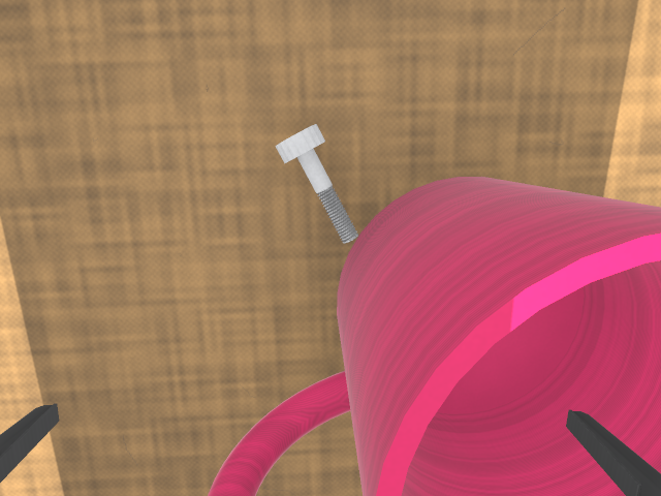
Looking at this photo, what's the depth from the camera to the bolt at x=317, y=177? 113 mm.
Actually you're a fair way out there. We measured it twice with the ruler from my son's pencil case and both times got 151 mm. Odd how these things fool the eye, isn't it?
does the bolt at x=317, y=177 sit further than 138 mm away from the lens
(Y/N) Y.
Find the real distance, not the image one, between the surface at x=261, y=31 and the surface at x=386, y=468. 140 mm.
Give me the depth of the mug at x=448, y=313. 72 mm.
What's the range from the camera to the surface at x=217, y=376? 178 mm.
